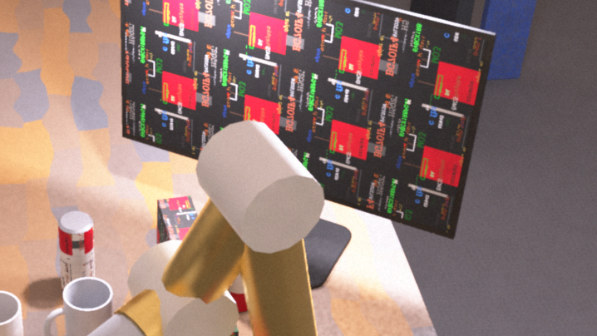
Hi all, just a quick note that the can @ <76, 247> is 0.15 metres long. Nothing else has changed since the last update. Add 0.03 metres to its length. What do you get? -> 0.18 metres.
